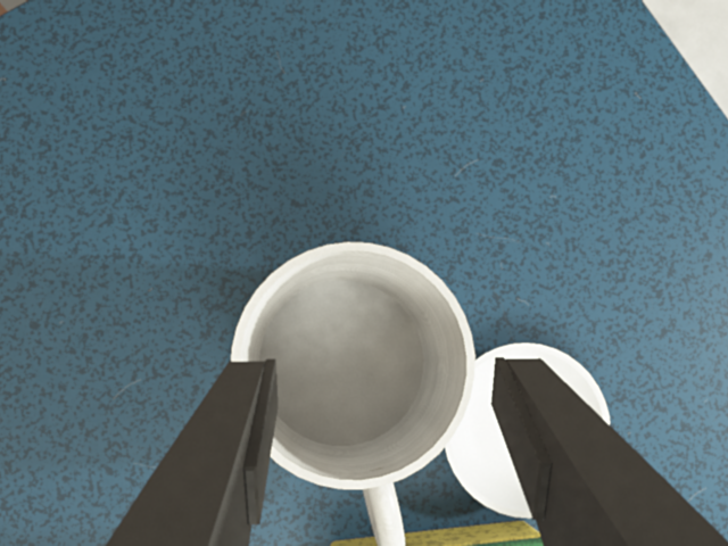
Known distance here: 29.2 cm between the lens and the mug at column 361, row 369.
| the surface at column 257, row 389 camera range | 11 cm |
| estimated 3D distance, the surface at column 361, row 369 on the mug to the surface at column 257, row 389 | 18.4 cm |
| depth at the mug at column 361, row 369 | 29.2 cm |
